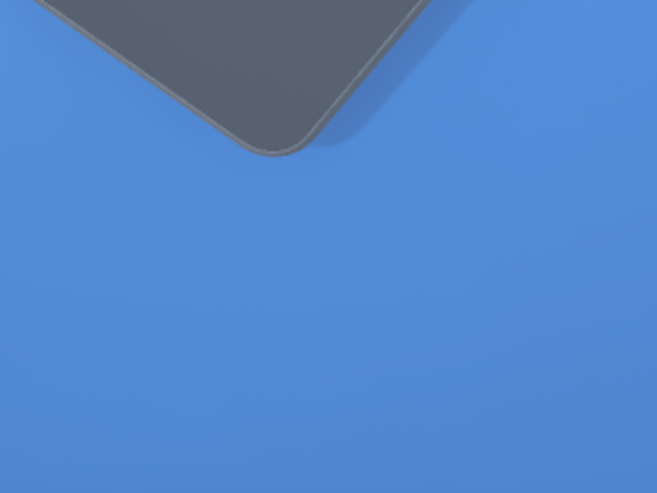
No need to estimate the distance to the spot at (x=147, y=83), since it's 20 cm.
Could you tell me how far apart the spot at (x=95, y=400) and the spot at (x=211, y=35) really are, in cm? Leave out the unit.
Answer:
10.7
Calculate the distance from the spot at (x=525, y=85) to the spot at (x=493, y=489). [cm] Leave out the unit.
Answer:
11.4
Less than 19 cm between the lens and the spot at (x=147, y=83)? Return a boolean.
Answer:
False
